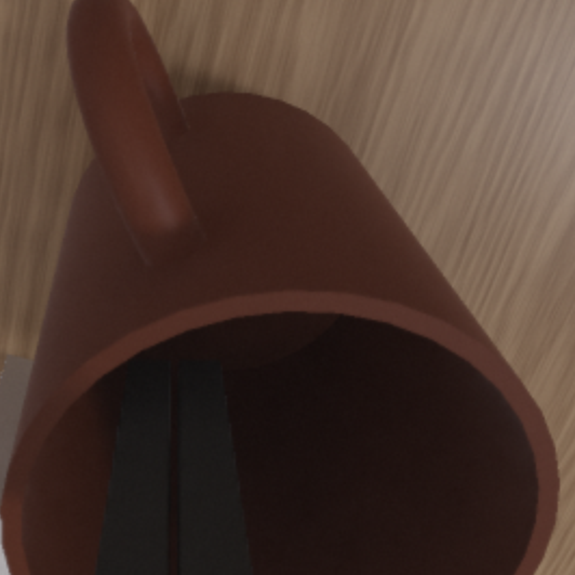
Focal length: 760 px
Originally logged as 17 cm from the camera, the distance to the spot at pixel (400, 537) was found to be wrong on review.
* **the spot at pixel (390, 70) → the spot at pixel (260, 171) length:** 6.6 cm
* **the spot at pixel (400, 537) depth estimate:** 15.4 cm
